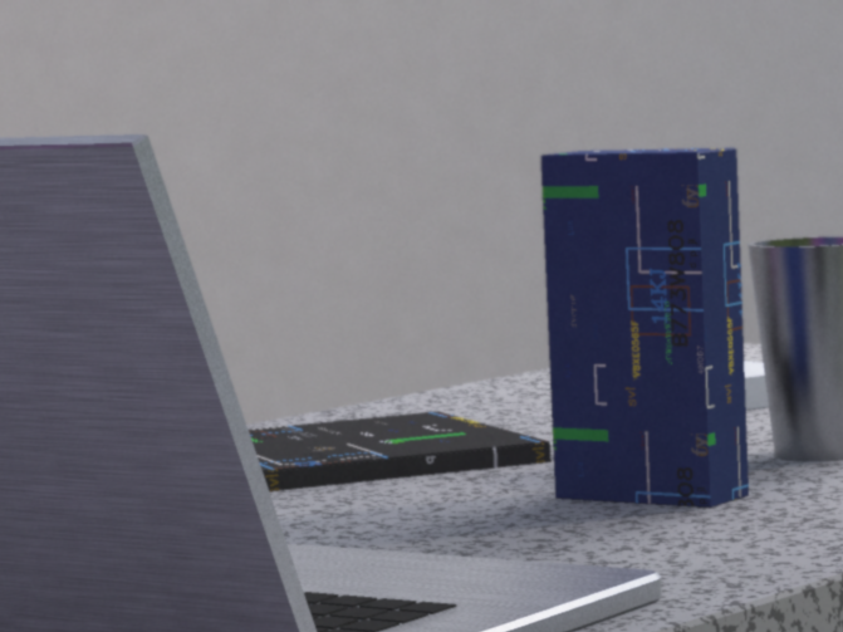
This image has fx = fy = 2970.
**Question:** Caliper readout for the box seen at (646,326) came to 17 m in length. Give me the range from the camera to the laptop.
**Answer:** Approximately 99.9 centimeters.

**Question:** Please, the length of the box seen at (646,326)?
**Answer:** That 17 m doesn't fit this picture. I'd estimate 17.2 centimeters.

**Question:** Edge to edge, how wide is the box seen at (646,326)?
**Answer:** Approximately 9.7 centimeters.

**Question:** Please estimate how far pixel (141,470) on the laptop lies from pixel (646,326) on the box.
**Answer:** Approximately 48.1 centimeters.

